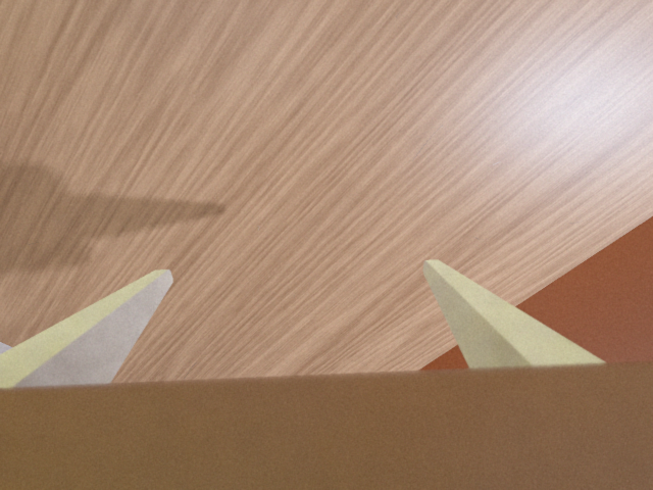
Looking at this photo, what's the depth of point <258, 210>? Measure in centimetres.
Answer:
About 19.9 cm
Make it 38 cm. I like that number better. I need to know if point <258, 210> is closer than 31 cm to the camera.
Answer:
Yep
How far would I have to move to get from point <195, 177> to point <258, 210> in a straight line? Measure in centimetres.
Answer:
About 4.6 cm
